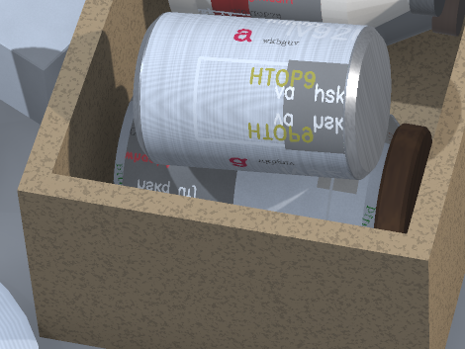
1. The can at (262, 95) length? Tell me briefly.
0.13m end to end.
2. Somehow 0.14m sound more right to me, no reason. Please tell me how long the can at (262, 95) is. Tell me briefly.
It comes to about 0.13m.
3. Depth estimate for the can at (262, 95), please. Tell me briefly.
The can at (262, 95) sits about 1.76m away.
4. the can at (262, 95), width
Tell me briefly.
Just about 0.07m.
